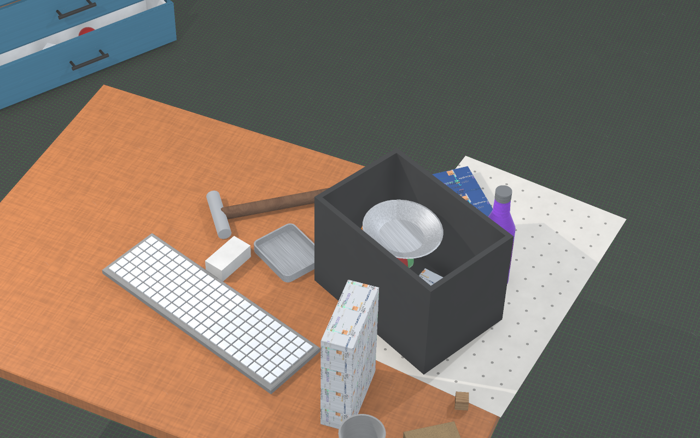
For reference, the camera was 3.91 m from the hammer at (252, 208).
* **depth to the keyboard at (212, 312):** 3.66 m
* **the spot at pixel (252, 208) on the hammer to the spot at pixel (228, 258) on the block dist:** 0.21 m
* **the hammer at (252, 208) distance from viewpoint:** 3.91 m
